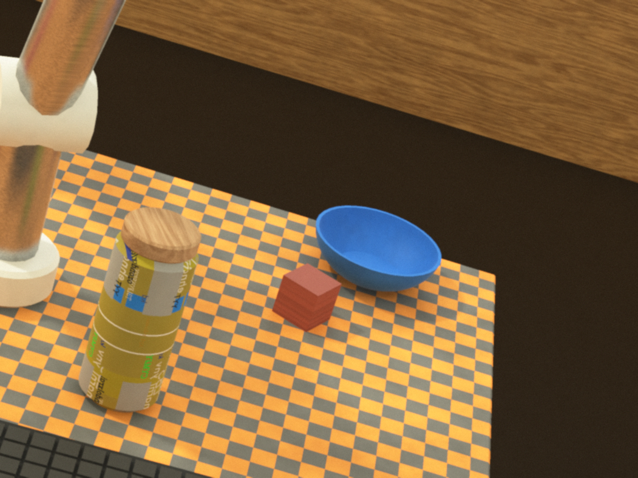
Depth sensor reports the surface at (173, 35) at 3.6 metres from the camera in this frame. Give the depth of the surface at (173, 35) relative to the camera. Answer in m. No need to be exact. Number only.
3.6
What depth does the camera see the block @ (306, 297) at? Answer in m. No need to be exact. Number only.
1.3
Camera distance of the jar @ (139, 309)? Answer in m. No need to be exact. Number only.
1.1
